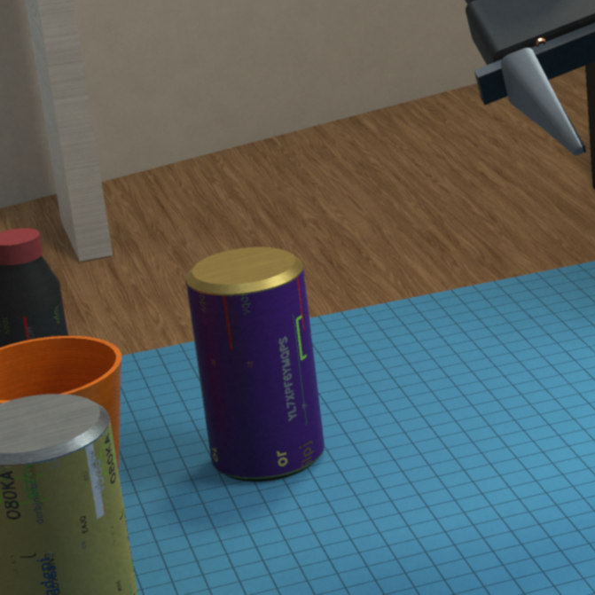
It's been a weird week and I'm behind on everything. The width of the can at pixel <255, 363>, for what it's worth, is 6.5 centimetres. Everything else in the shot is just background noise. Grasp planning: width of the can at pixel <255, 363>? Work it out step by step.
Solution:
Actual size = 6.5 cm (from the question)
So the width is 6.5 cm.
